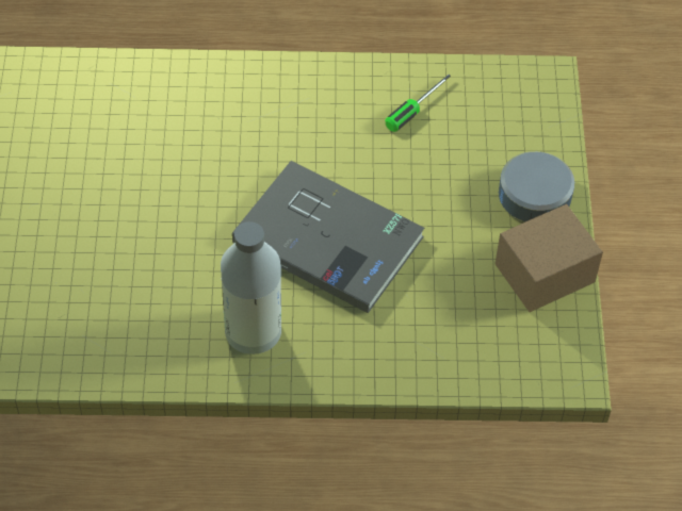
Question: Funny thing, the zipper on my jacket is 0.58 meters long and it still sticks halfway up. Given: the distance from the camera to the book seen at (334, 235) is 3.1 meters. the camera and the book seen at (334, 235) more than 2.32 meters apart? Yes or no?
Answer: yes

